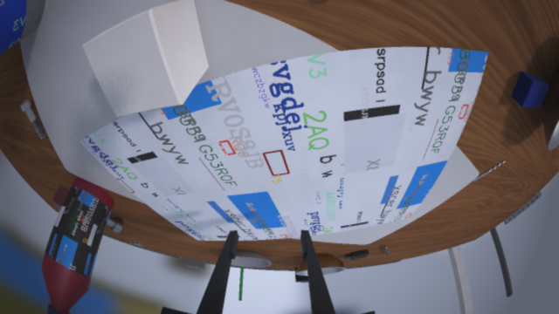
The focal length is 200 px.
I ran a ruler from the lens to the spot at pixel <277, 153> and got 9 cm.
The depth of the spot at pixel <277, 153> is 9 cm.
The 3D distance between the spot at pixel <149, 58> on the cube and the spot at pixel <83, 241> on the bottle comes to 17 cm.
